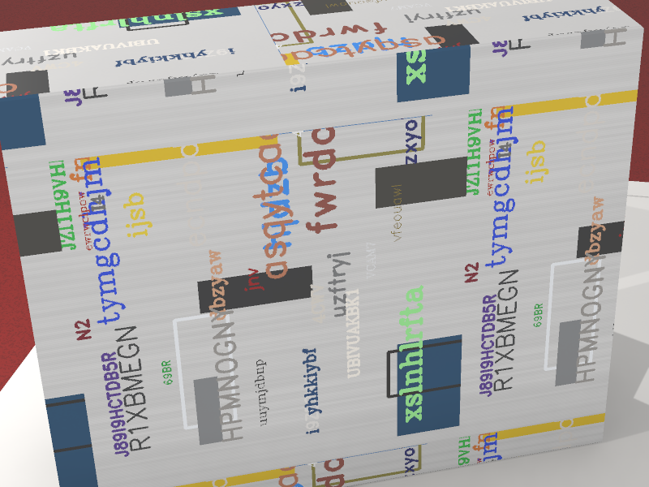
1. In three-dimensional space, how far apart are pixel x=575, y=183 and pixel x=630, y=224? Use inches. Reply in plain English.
About 8.5in, straight-line.
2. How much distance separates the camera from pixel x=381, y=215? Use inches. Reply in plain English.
Roughly 16.2in.
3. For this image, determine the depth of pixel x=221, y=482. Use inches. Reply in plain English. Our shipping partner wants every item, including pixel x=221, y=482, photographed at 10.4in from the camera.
Estimated at 17.8in.
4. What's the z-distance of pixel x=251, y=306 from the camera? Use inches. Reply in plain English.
It's roughly 16.5in from the lens.
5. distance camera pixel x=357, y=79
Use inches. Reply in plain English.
15.2in from the camera.
